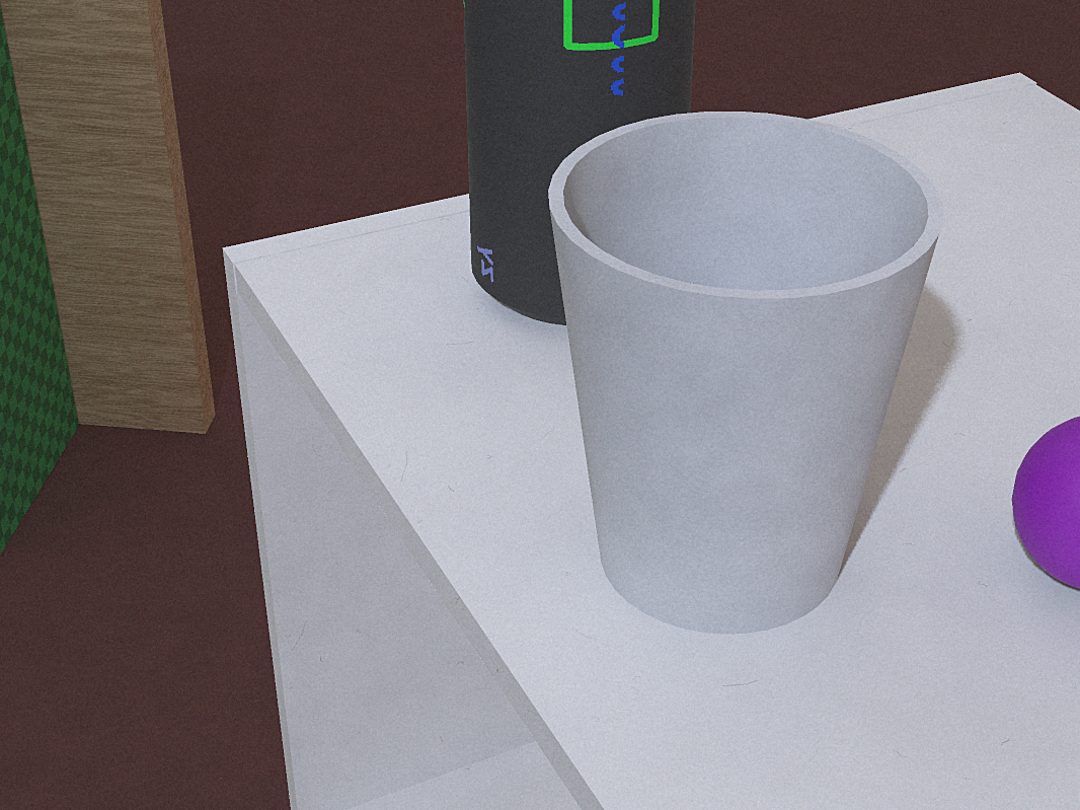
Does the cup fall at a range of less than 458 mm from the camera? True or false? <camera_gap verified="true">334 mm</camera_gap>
true
